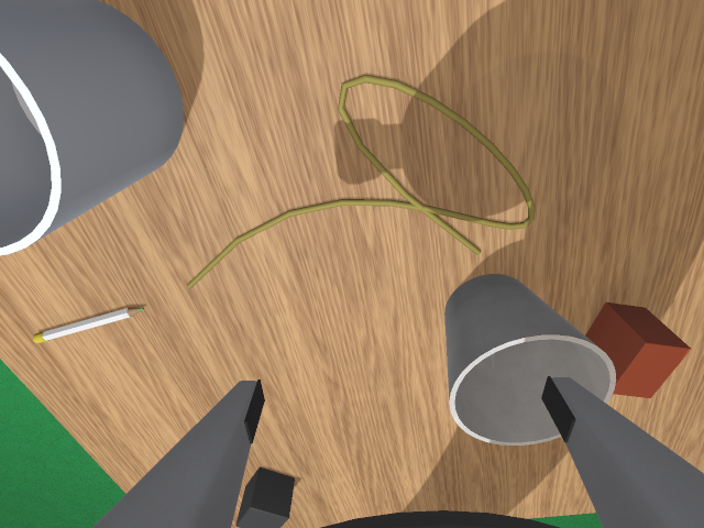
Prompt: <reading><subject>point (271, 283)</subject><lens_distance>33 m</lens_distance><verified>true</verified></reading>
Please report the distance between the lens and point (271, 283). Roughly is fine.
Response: About 0.26 m, going by the photo. Is 33 m a typo?

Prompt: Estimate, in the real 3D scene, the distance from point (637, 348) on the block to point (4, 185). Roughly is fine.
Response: ~0.36 m

